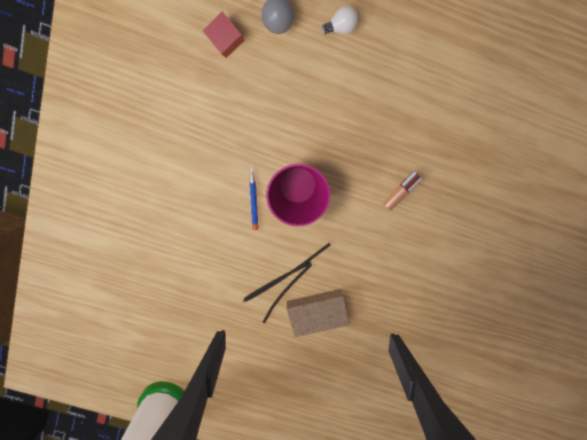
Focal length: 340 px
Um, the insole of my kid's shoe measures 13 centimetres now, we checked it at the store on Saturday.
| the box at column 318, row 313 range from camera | 56 centimetres |
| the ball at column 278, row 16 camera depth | 43 centimetres |
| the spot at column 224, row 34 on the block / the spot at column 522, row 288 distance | 60 centimetres |
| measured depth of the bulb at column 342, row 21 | 44 centimetres |
